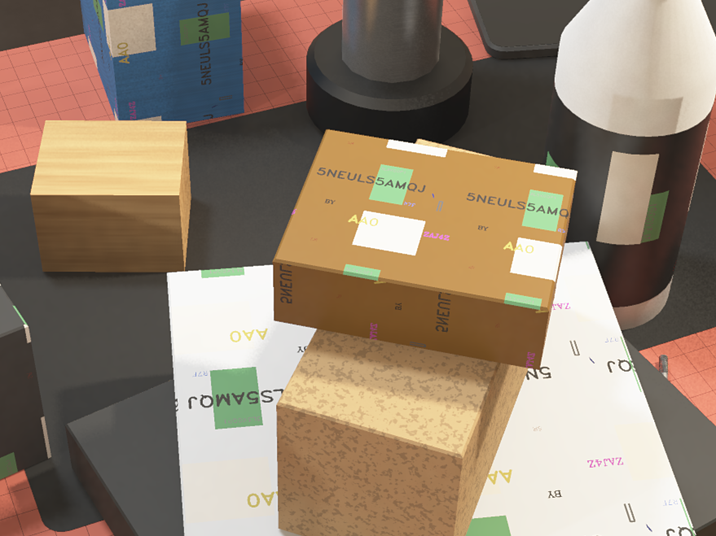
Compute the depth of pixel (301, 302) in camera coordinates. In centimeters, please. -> 48.8 cm
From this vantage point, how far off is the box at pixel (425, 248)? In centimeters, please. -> 48.4 cm
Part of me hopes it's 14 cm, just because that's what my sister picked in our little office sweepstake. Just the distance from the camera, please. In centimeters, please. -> 48.4 cm
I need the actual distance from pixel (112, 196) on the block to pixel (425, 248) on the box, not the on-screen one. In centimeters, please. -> 21.8 cm
